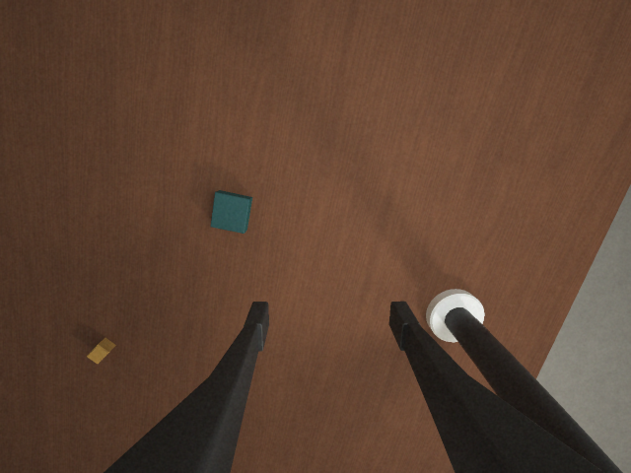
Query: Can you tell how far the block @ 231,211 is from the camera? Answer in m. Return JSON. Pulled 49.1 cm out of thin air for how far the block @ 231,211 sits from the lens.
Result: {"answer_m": 0.423}
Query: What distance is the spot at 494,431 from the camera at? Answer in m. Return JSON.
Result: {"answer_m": 0.08}
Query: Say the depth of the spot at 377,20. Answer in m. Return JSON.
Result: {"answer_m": 0.386}
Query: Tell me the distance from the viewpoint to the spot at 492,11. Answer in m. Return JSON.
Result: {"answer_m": 0.386}
